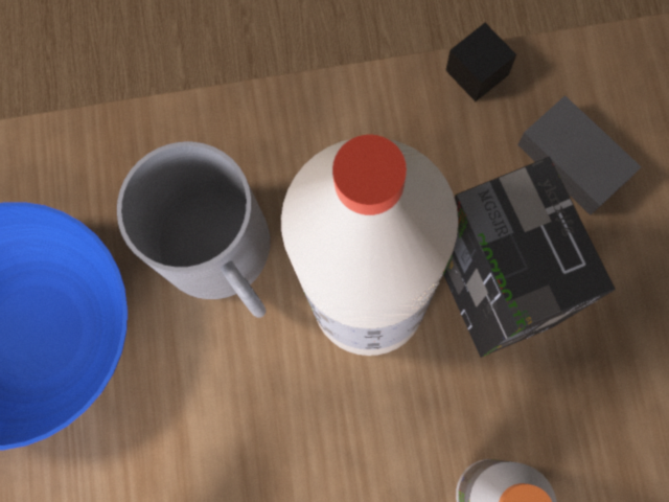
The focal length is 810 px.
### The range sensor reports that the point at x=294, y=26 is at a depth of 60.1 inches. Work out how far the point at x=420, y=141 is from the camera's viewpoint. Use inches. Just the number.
26

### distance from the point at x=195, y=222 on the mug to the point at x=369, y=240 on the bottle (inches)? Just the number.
12.4

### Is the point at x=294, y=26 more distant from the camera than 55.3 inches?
Yes

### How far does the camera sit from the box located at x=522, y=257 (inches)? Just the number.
18.5

